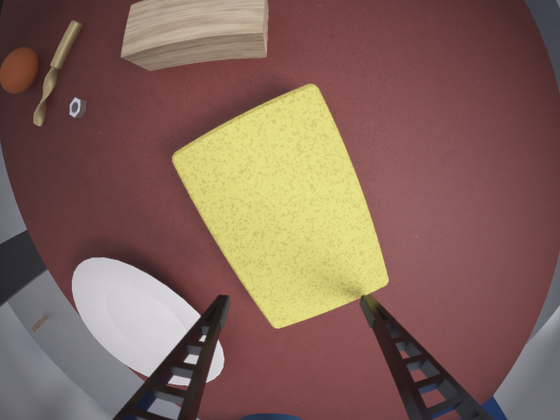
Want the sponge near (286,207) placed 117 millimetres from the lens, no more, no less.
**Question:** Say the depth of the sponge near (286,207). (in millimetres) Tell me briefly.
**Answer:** 101 millimetres.

